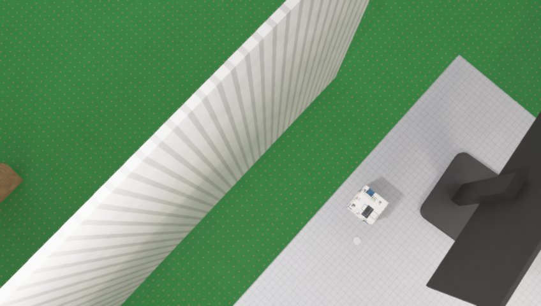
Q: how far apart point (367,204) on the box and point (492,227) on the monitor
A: roughly 11.8 inches
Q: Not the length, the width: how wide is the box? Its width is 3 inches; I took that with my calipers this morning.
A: 3 inches
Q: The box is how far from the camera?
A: roughly 44.8 inches
